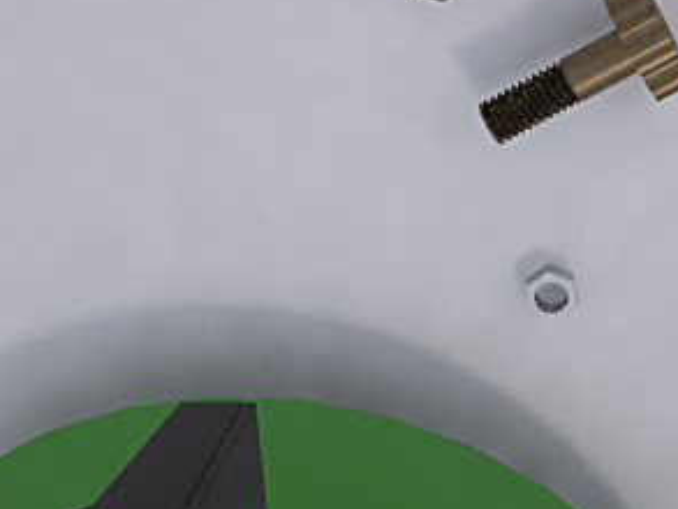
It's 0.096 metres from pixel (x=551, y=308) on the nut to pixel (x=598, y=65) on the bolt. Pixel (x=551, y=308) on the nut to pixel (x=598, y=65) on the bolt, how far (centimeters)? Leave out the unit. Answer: 9.6
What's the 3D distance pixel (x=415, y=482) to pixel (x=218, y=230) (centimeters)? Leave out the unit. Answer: 11.5
